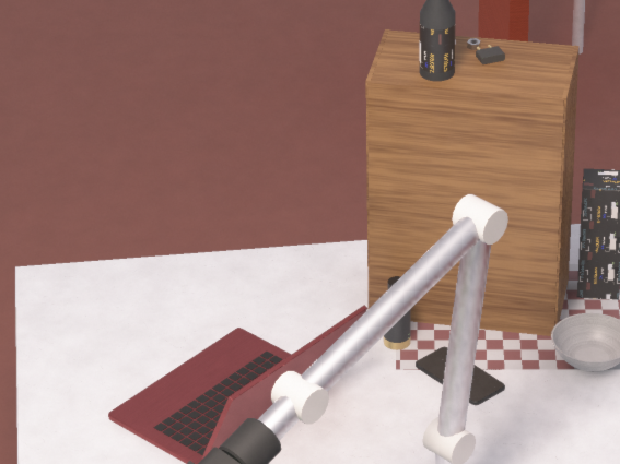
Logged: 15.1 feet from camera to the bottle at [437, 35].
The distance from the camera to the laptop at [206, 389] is 15.6 feet.
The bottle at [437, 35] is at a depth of 15.1 feet.
